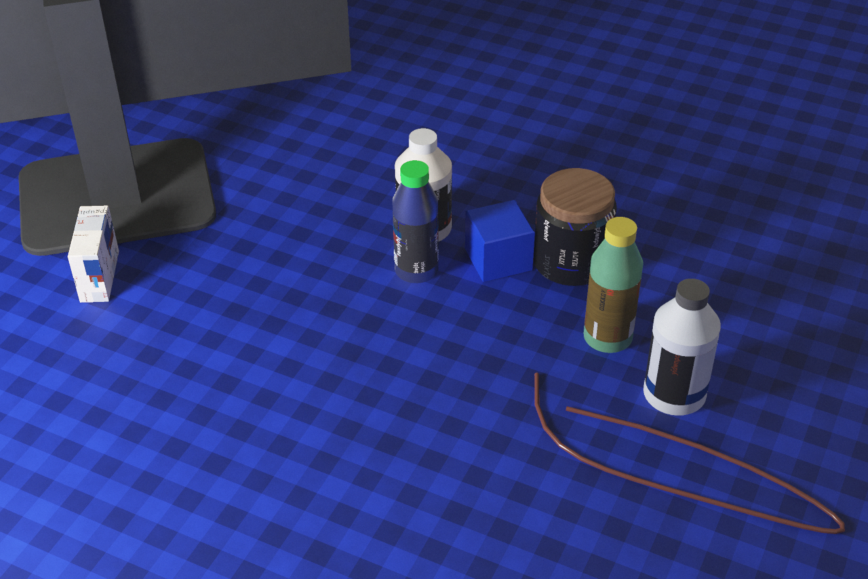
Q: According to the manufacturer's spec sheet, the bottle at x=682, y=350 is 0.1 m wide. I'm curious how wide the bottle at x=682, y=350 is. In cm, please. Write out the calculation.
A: Real size ≈ 10.0 cm (as stated)
No estimate is needed, so the answer is 10.0 cm.
